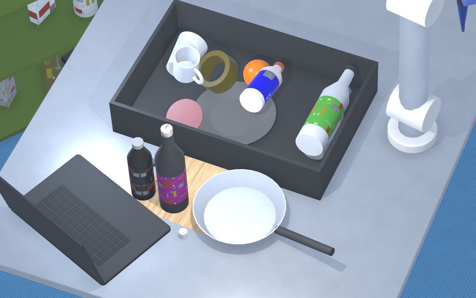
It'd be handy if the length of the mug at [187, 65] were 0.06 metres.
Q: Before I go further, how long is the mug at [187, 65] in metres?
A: approximately 0.1 metres
